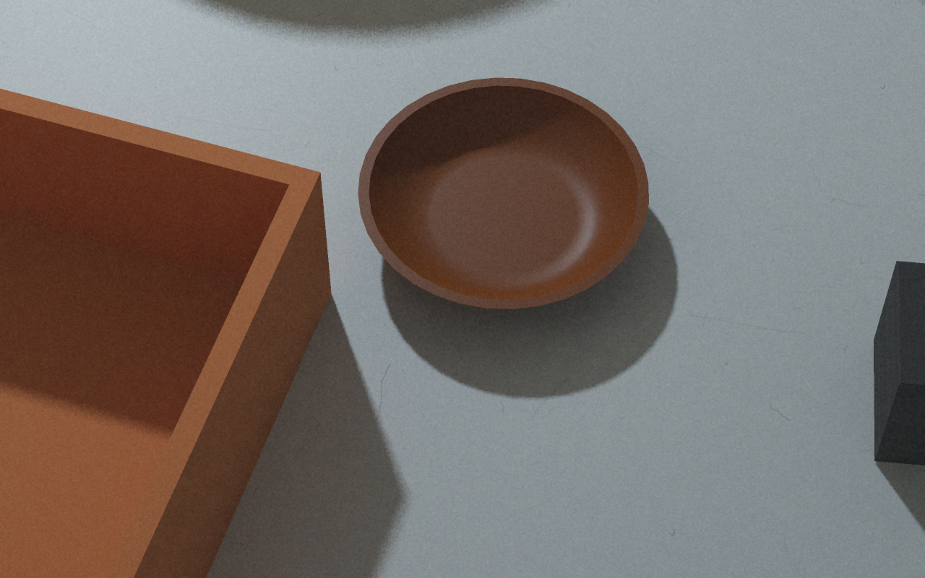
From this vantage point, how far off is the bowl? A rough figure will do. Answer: Roughly 0.59 metres from the viewpoint.
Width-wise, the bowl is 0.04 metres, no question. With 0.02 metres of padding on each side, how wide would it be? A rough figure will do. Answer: It works out to 0.08 metres.
